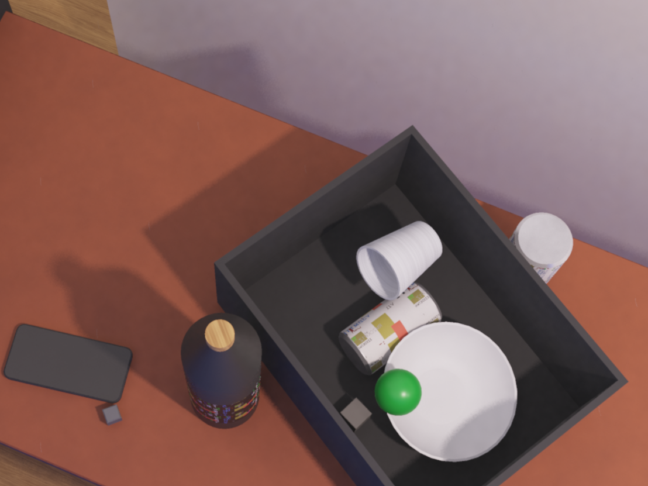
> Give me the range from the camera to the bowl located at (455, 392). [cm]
152
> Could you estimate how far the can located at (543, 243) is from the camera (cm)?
148
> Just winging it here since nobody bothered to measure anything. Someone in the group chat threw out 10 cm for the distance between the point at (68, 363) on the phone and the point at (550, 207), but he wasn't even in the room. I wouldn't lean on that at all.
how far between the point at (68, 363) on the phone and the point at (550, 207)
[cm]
103
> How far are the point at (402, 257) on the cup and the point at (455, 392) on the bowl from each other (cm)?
21
